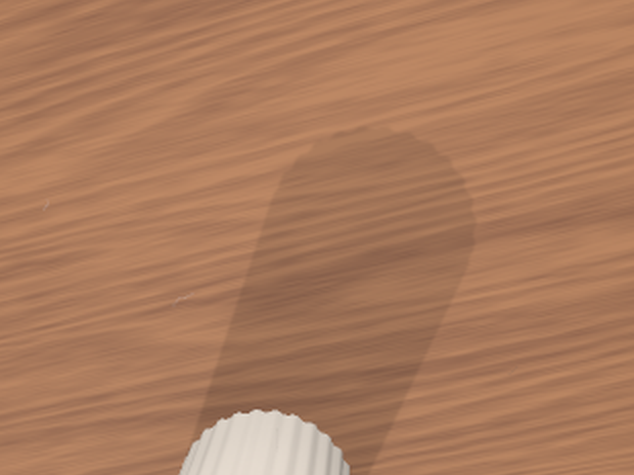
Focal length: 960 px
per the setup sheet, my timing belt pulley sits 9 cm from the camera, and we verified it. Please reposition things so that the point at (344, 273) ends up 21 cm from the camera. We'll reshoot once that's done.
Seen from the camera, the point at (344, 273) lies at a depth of 19 cm.
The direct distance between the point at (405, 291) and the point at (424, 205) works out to 2 cm.
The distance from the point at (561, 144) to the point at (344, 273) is 5 cm.
